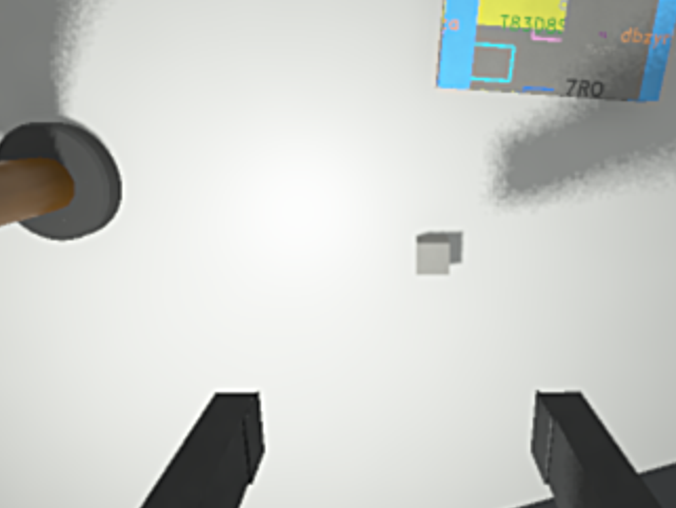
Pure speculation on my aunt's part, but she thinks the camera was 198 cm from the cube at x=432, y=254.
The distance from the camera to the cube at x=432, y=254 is 35 cm.
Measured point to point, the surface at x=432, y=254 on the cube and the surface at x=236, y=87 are 19 cm apart.
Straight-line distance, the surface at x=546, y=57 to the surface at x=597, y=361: 25 cm.
